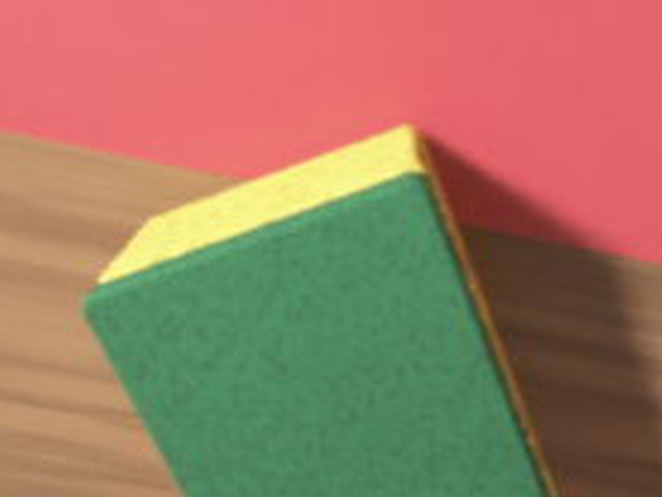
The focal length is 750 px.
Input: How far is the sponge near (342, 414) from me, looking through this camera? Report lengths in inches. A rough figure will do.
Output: 5
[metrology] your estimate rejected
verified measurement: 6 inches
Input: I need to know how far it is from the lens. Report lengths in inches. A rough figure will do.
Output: 6
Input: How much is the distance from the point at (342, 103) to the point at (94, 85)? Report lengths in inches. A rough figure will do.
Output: 2
